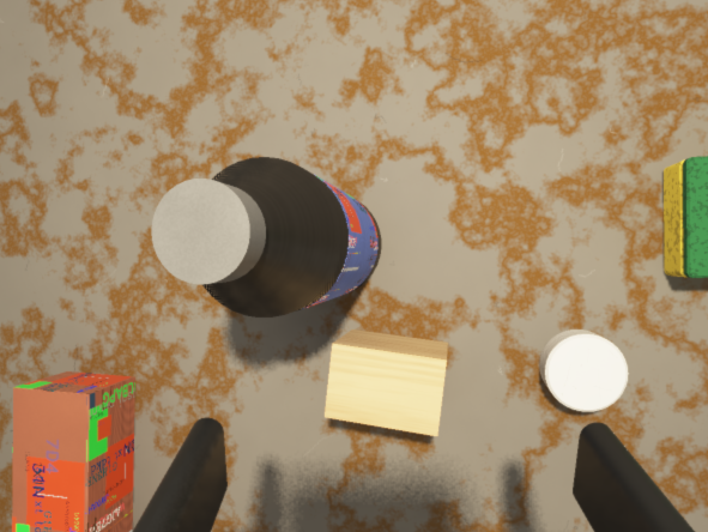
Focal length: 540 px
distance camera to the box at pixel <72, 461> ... 29.6 cm
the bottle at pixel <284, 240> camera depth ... 17.4 cm
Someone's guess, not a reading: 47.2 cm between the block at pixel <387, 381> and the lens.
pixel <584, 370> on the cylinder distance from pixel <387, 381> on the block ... 10 cm
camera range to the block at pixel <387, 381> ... 25.6 cm
